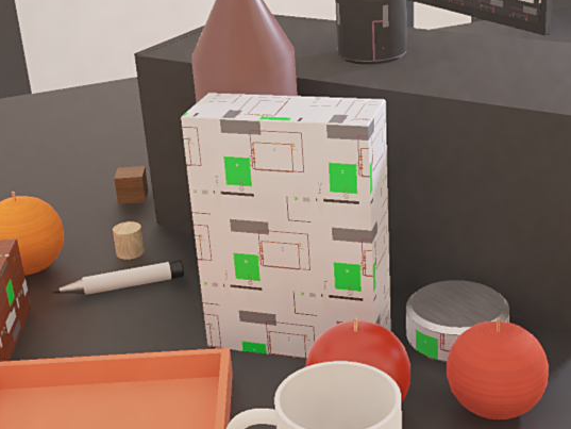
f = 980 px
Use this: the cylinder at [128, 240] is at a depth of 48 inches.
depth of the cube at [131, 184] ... 54.1 inches
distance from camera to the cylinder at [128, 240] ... 48 inches
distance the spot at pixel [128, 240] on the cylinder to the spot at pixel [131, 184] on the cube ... 6.8 inches
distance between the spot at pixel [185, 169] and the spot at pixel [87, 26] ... 112.3 inches
